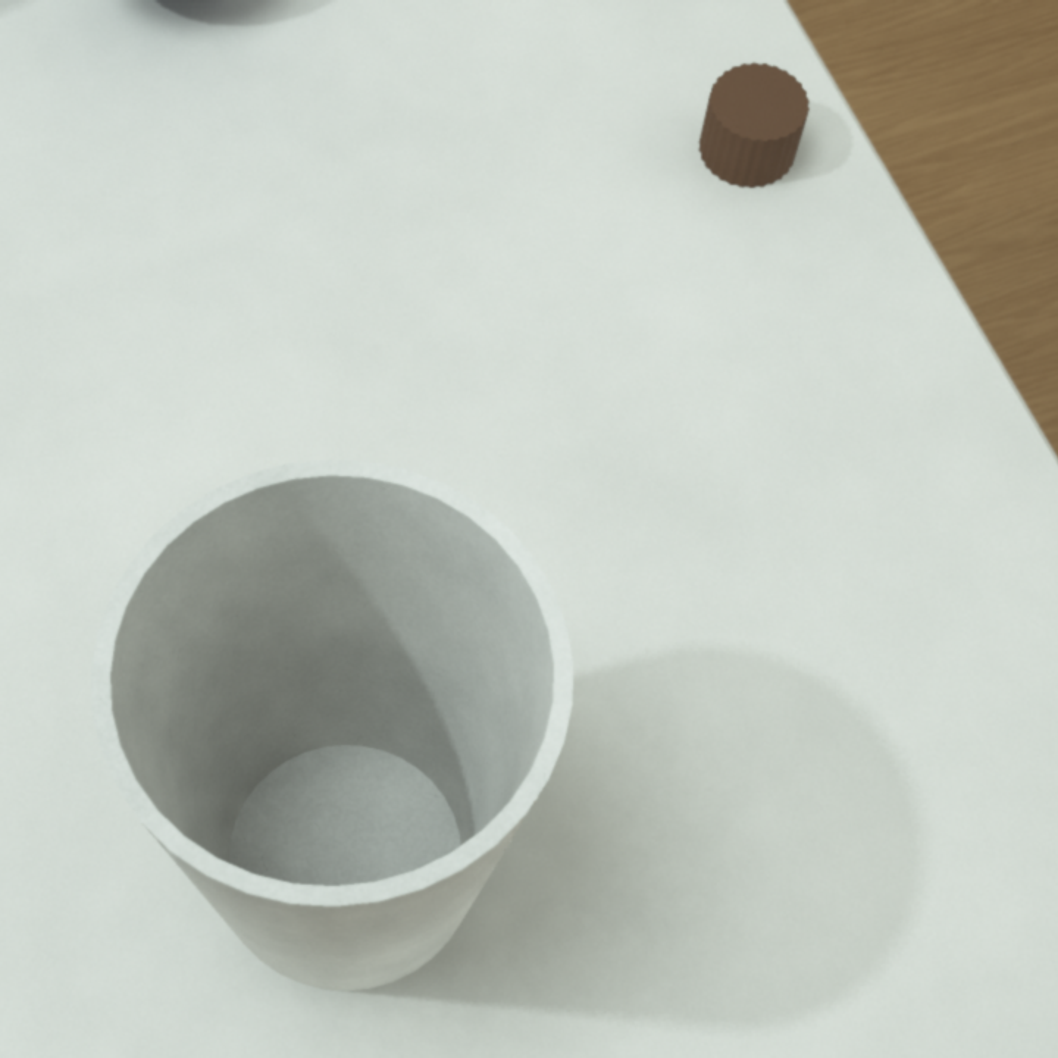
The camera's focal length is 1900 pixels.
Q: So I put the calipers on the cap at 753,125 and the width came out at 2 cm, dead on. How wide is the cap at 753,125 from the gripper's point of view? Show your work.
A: True size = 2.0 cm (as stated)
There's nothing to calculate: the width is 2.0 cm.
